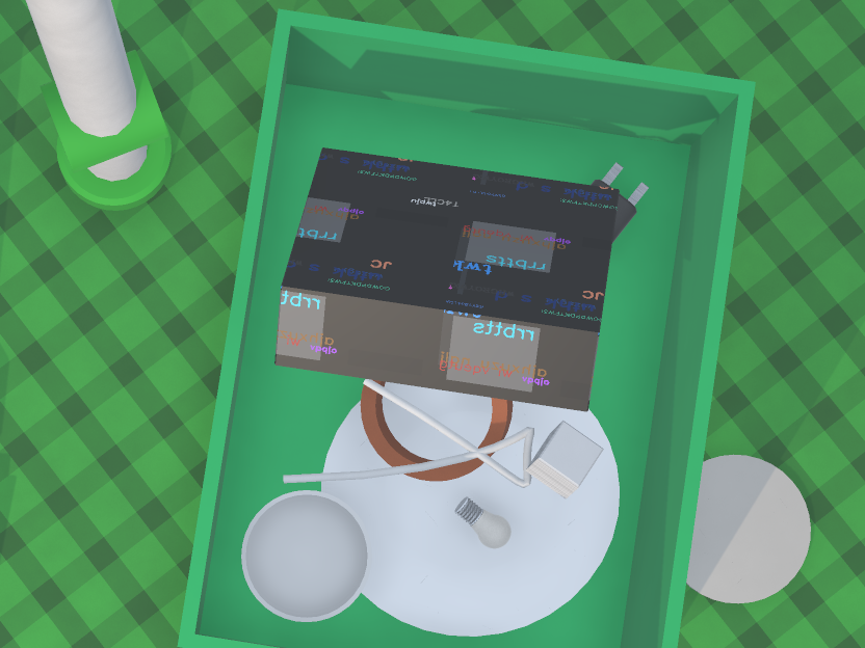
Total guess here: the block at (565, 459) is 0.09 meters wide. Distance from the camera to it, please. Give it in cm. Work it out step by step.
Real size ≈ 3.3 cm
Edge pixels: (543, 444), (586, 475)
Size in the image = √((586 - 543)² + (475 - 444)²) = 53 px
Focal length ≈ 3240 px
Distance = focal length · real size / size in the image = 3240 · 3.3 / 53 = 201.7 cm
